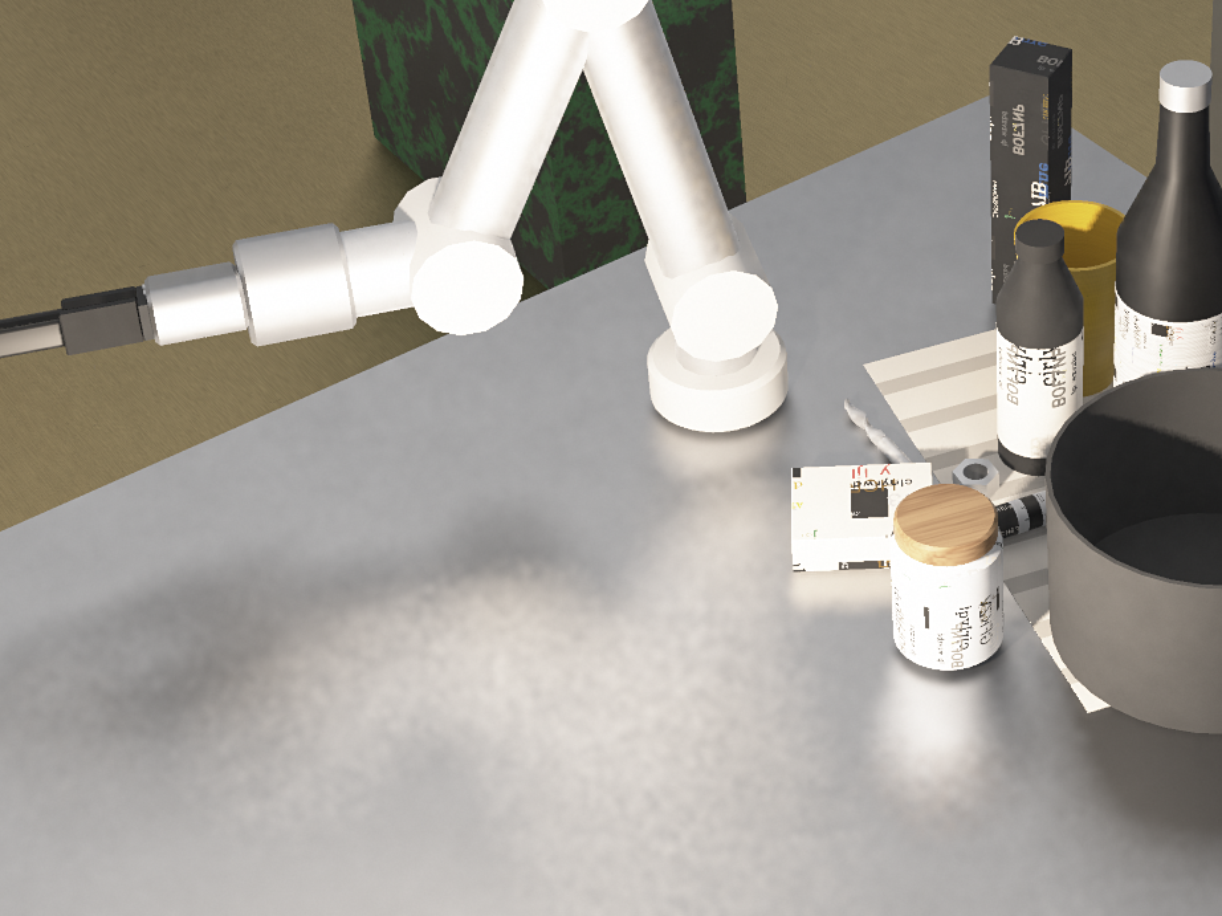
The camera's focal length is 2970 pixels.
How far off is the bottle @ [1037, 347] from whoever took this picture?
1.84 m.
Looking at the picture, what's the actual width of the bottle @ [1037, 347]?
0.05 m.
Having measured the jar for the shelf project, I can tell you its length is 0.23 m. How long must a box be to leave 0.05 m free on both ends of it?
0.33 m.
